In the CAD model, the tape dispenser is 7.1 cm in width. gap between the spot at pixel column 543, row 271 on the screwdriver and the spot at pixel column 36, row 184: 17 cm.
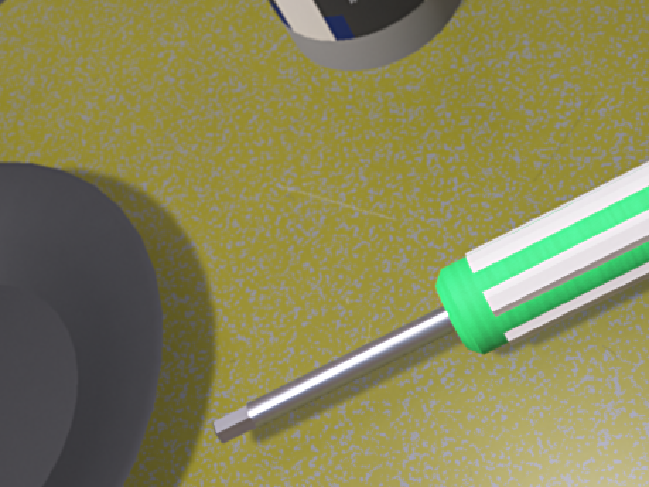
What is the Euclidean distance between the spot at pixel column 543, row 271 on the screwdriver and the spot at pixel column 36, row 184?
Straight line: 17 cm.
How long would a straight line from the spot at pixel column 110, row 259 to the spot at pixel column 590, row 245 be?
14.3 cm
